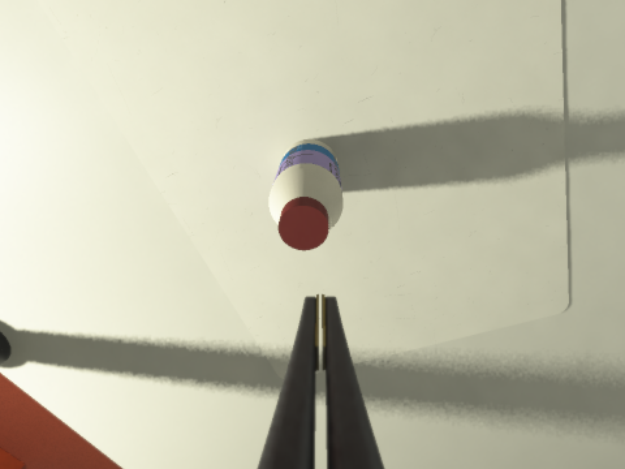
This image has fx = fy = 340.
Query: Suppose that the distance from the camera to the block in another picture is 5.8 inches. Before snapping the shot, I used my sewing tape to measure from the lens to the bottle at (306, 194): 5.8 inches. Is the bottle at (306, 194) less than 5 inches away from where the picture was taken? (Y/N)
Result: N
